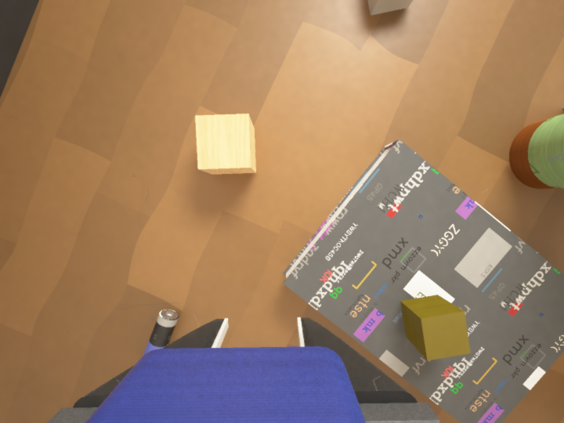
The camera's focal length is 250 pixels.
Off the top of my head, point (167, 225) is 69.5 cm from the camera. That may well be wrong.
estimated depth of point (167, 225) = 19.7 cm
